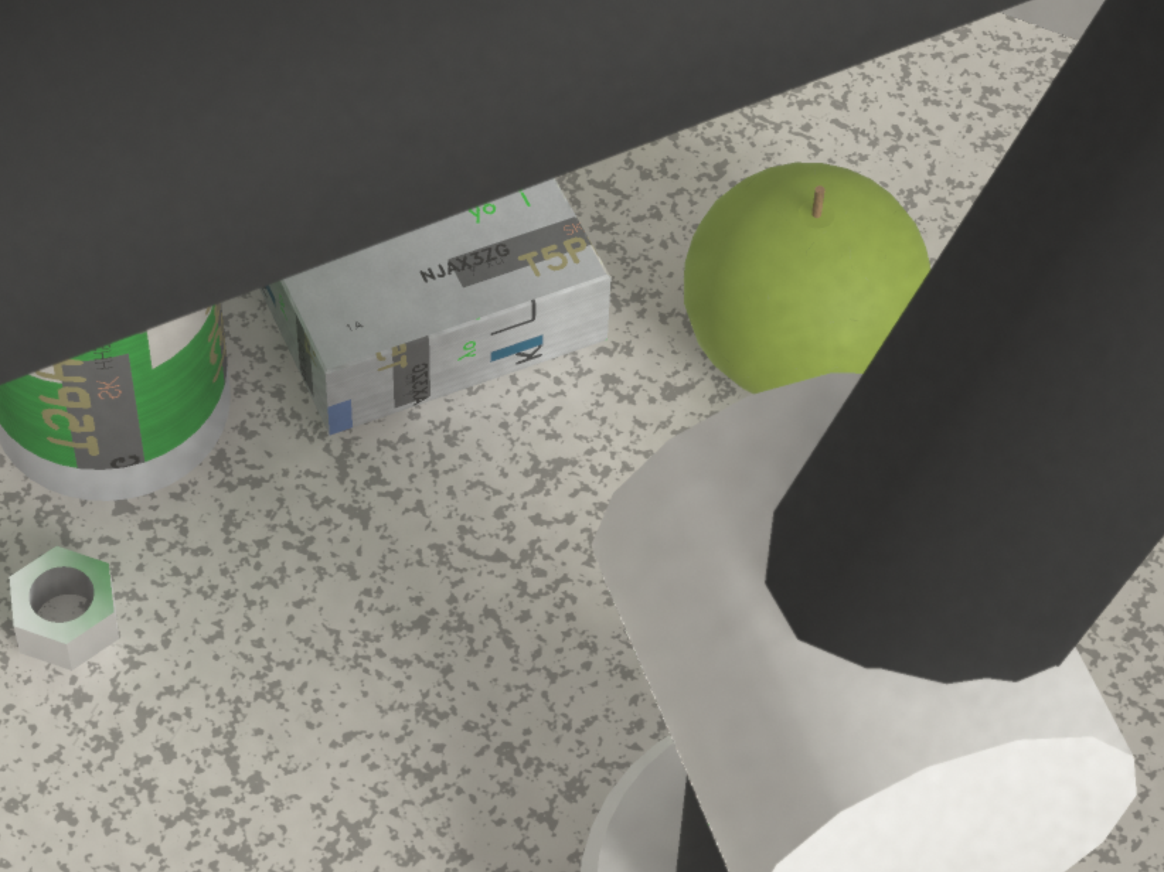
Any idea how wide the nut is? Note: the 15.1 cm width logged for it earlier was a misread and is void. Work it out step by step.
Distance ~ 79.5 cm
Opposite edges: (13, 614), (113, 602)
Span in the image = sqrt((113 - 13)**2 + (614 - 602)**2) = 101 px
Focal length ~ 3130 px
Physical span = distance * span in the image / focal length = 79.5 * 101 / 3130 = 2.6 cm
